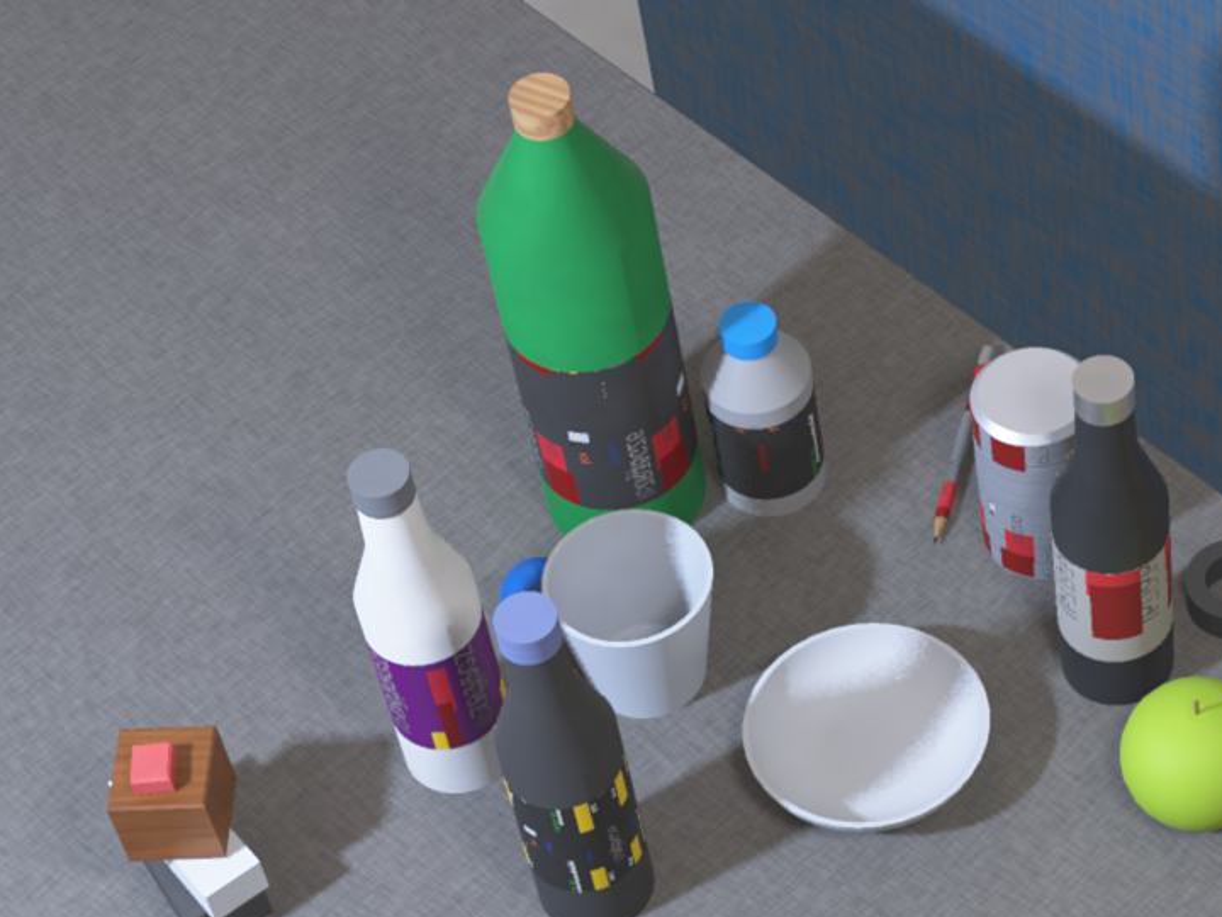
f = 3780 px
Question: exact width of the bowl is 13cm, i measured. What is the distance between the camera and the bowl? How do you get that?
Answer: True size = 13.0 cm (given)
Edges: (744, 727), (988, 727)
Size in the image = 988 − 744 = 244 px
Depth = focal length × true size ÷ size in the image = 3780 × 13.0 ÷ 244 = 201.4 cm
